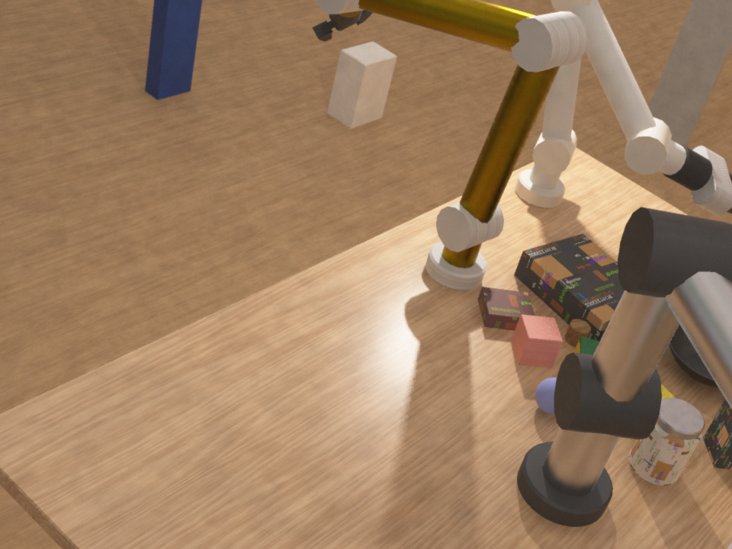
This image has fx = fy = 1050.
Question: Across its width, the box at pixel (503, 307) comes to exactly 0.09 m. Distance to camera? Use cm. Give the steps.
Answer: True span = 9.0 cm (your figure)
Opposite edges: (480, 306), (533, 313)
Apparent span = √((533 − 480)² + (313 − 306)²) = 53 px
Depth = focal length × true span ÷ apparent span = 1050 × 9.0 ÷ 53 = 178.3 cm
